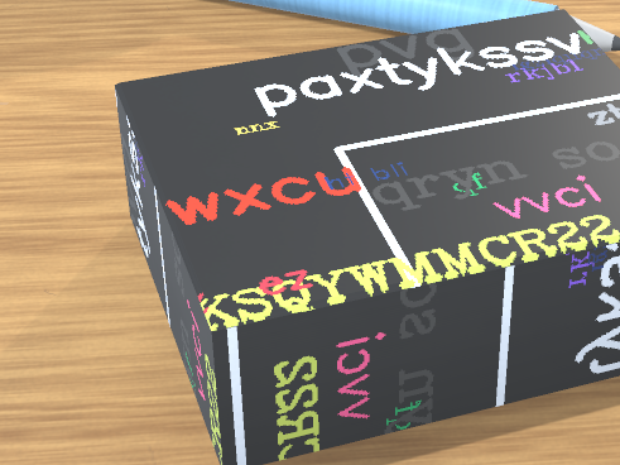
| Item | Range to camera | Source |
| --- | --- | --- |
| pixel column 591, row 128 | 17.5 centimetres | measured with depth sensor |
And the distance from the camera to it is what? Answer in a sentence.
The stated value is 17.5 centimetres.
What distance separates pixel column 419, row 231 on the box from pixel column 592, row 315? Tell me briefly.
Straight line: 2.2 centimetres.
